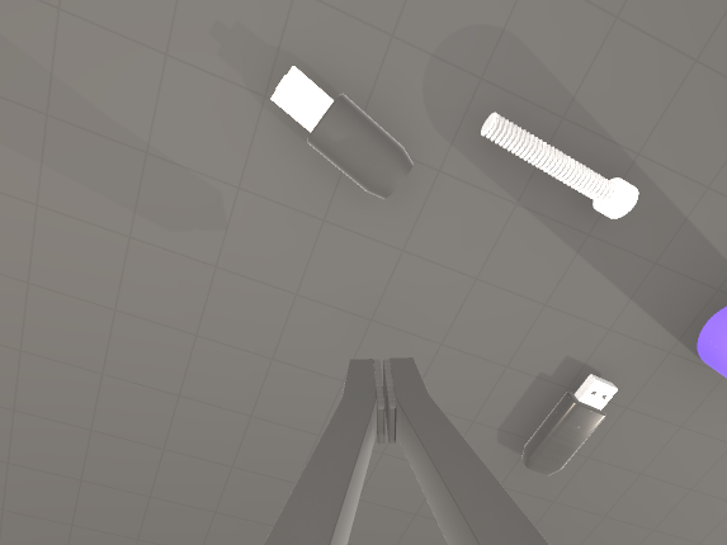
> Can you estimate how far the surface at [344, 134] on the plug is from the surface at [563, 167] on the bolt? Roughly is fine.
7 centimetres
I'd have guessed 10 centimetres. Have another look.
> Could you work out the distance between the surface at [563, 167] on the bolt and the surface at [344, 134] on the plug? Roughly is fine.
7 centimetres
